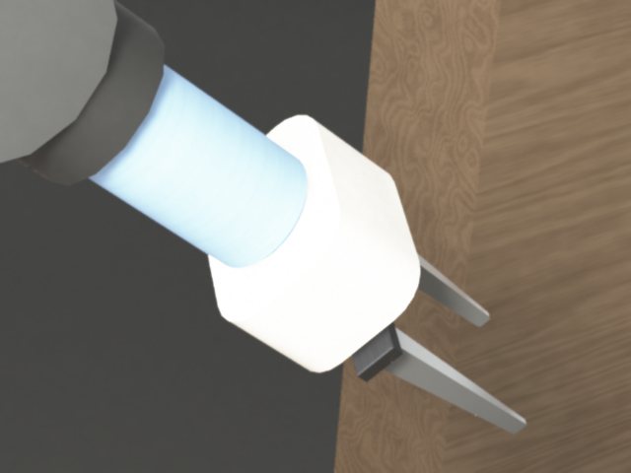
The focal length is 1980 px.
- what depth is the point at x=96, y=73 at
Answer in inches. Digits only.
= 24.3
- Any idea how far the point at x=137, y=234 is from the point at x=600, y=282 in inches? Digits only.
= 49.2
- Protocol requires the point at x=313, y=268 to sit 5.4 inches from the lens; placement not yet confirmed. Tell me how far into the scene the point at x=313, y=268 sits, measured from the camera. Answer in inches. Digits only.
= 26.5
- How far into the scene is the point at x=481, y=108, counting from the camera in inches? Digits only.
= 56.3
